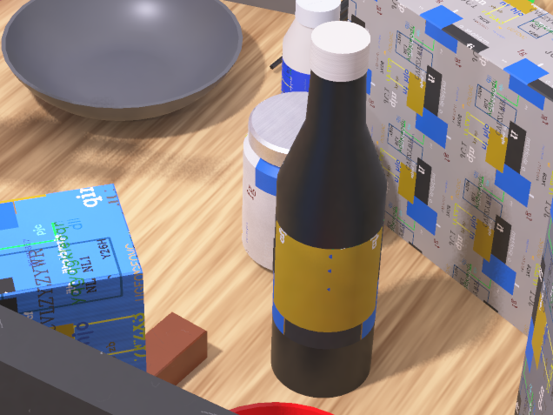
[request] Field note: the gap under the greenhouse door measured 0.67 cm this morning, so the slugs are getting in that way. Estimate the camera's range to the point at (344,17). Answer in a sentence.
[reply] The depth at the point at (344,17) is 121.6 cm.
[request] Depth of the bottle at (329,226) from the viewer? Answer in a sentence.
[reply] The depth at the bottle at (329,226) is 83.1 cm.
